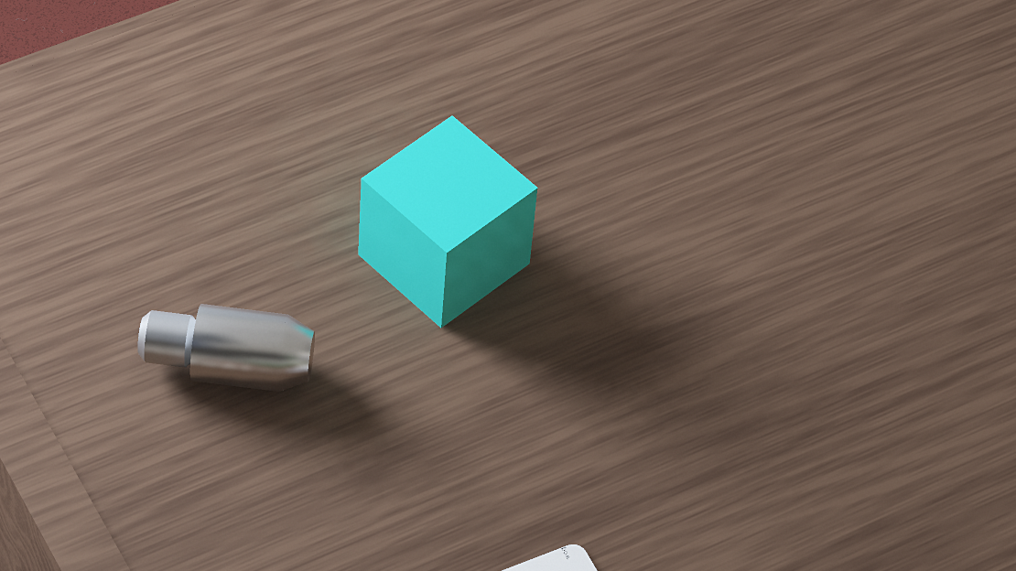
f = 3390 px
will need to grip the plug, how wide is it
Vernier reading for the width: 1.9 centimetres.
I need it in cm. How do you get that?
True span = 1.9 cm (given)
Answer: 1.9 cm
